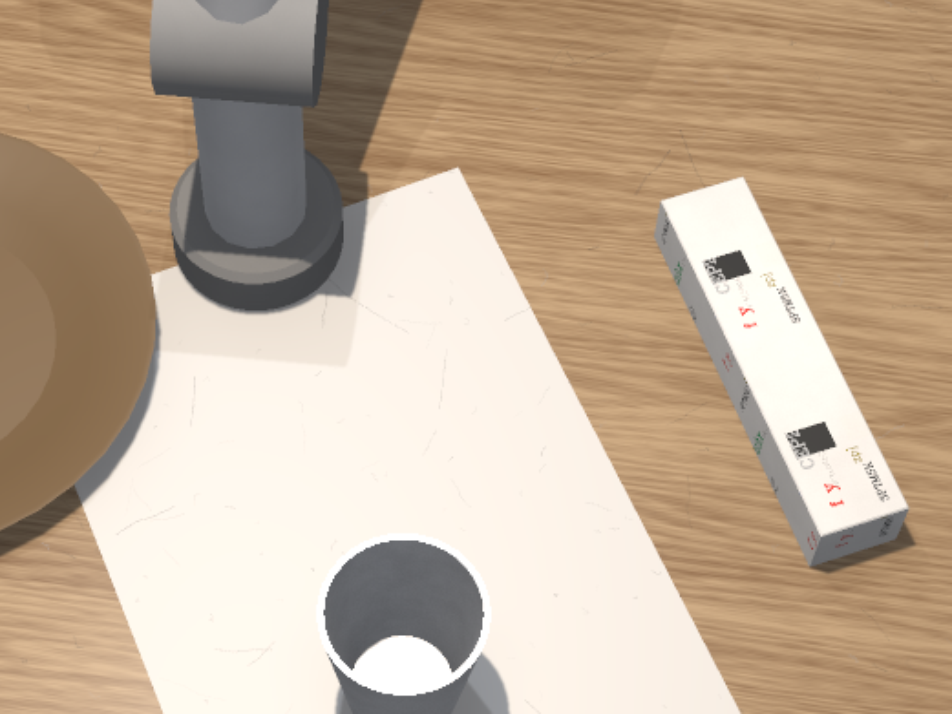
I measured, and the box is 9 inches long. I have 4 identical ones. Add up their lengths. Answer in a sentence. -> That comes to 36 inches.
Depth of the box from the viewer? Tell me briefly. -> 53 inches from the camera.
